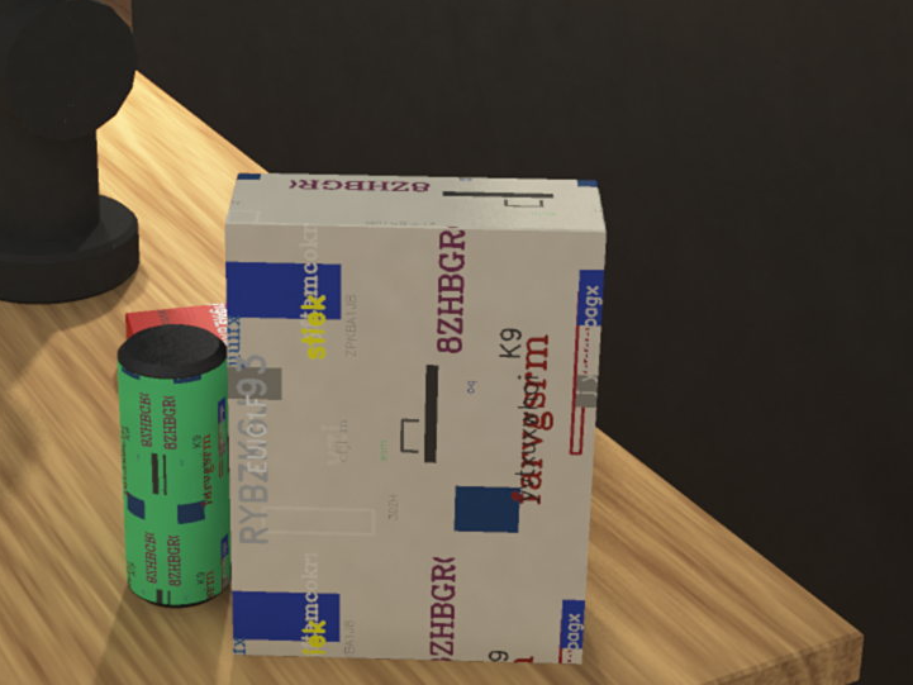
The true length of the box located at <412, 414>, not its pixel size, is 23.1 cm.
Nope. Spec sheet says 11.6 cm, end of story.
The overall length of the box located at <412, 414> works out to 11.6 cm.
